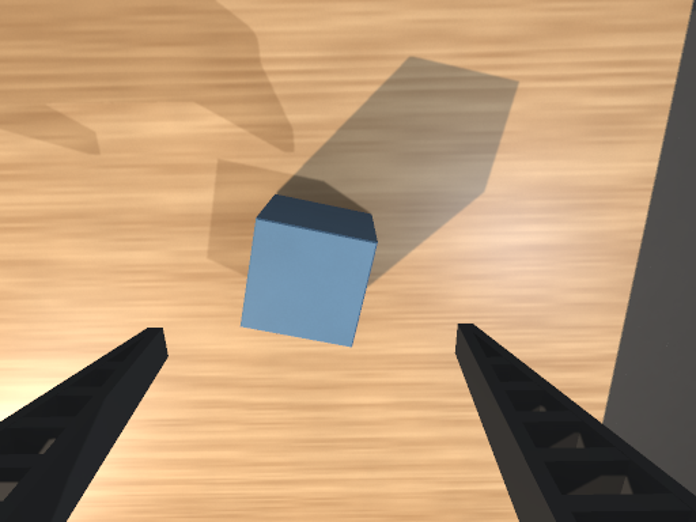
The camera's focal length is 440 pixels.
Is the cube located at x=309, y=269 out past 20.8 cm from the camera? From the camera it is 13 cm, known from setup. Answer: No
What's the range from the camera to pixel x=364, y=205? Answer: Approx. 16 cm
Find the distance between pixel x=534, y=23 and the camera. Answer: Approx. 14 cm
